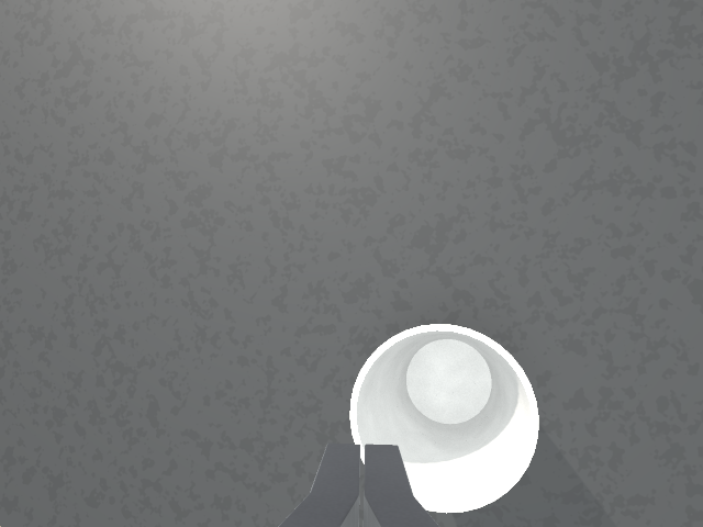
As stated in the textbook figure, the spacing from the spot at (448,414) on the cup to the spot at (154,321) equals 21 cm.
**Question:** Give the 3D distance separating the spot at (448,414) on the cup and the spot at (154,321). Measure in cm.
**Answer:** I get 21 cm.

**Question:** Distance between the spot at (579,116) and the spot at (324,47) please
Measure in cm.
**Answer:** Straight line: 17 cm.

